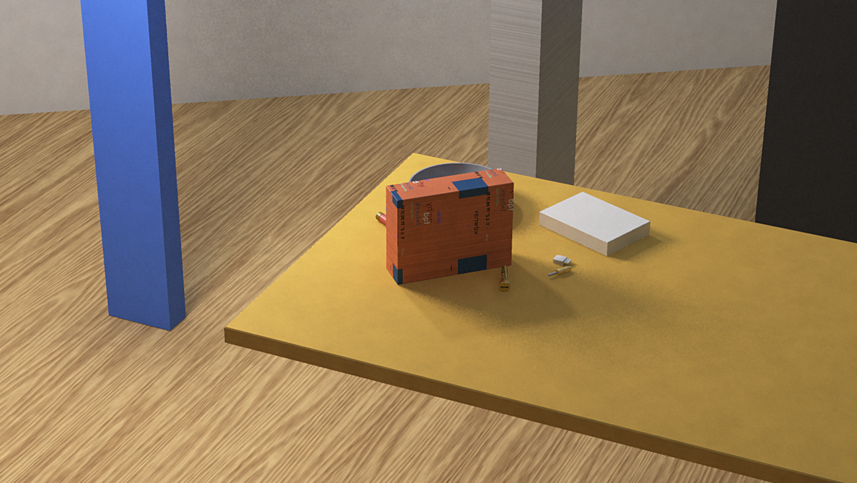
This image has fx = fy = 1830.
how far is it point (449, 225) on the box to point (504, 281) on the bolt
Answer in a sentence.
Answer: Between point (449, 225) on the box and point (504, 281) on the bolt, the distance is 13 cm.
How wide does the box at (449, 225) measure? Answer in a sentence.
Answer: The span of the box at (449, 225) from edge to edge is 21 cm.
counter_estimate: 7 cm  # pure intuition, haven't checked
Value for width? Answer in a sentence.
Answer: The physical width of the box at (449, 225) comes out to 21 cm.
